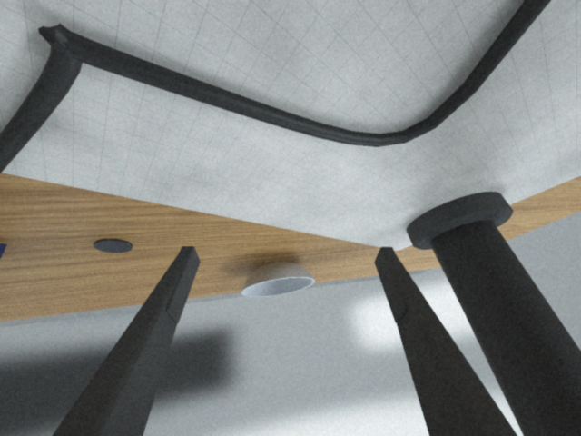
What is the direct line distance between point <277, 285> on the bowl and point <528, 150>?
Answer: That's roughly 0.281 m.
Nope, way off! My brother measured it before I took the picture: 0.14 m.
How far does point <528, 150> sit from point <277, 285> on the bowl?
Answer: Straight line: 0.14 m.
